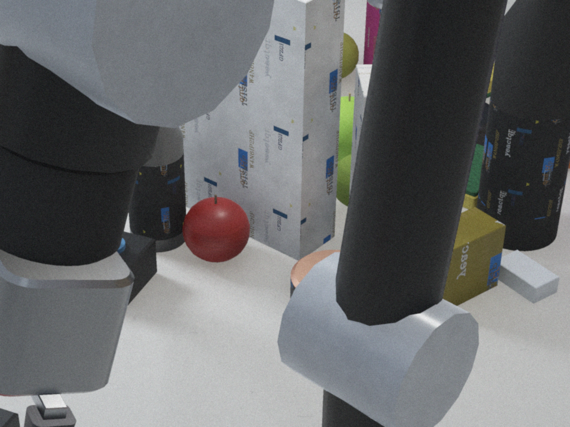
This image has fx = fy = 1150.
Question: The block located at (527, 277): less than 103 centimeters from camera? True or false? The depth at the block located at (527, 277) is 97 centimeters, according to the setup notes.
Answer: true

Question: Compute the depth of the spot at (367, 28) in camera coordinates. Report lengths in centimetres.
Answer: 129 centimeters

